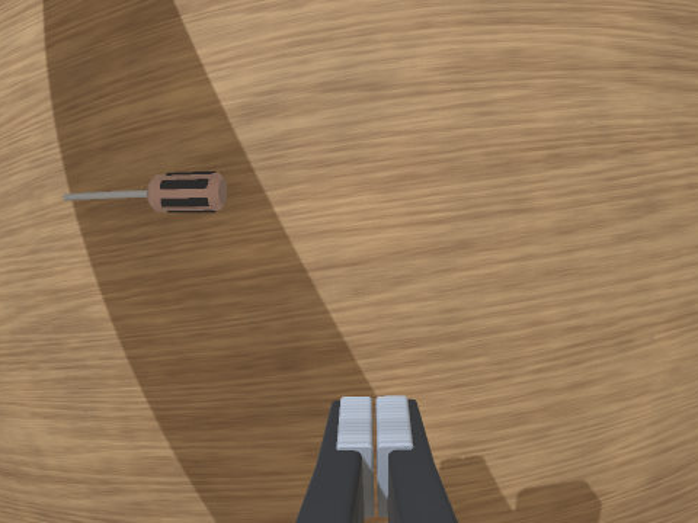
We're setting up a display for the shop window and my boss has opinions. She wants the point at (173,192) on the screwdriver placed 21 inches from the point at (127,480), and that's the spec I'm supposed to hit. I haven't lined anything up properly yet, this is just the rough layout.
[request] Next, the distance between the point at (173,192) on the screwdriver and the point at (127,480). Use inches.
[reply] 7.8
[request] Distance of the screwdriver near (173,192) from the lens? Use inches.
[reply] 8.9
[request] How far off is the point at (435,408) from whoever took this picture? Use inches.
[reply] 9.7
